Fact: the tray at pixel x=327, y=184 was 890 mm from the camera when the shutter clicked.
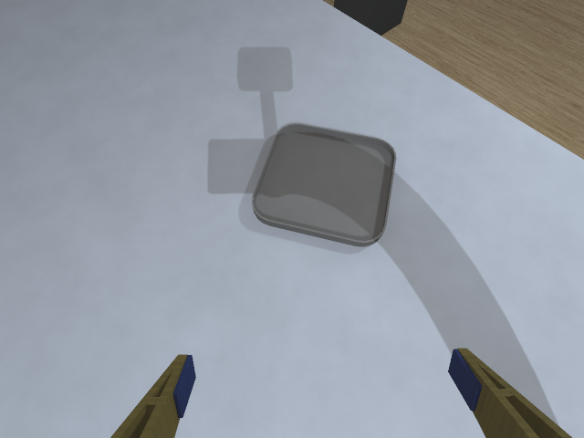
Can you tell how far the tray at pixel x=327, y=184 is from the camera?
890 mm.
